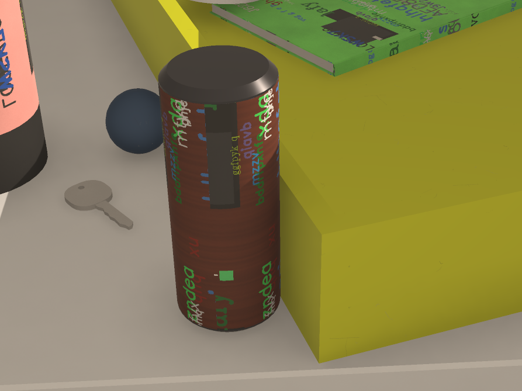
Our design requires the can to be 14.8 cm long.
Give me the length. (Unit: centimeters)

13.8 cm

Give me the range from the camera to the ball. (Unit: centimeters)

56.8 cm

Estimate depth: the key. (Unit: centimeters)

54.5 cm

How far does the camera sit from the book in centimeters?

75.4 cm

